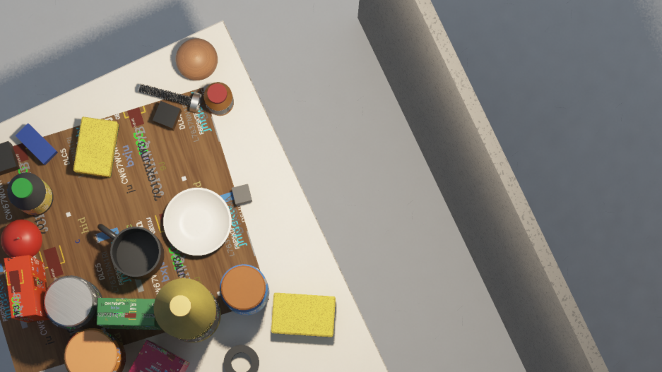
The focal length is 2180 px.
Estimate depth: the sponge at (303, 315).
3.4 m or so.

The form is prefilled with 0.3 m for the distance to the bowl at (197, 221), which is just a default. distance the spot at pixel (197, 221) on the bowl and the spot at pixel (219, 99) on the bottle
It comes to 0.2 m.

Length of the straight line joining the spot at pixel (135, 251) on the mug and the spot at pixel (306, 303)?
Just about 0.3 m.

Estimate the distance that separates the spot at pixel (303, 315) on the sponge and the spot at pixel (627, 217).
approx 0.9 m

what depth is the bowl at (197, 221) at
It's 3.4 m away.

